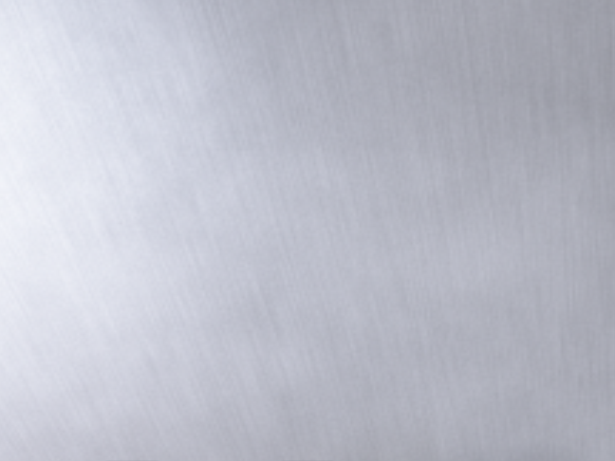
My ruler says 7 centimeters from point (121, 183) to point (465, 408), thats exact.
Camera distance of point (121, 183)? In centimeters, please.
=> 12 centimeters
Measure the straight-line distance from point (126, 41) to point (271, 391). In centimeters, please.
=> 6 centimeters
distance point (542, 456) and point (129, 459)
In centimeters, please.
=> 7 centimeters
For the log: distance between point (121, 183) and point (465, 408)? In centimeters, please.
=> 7 centimeters
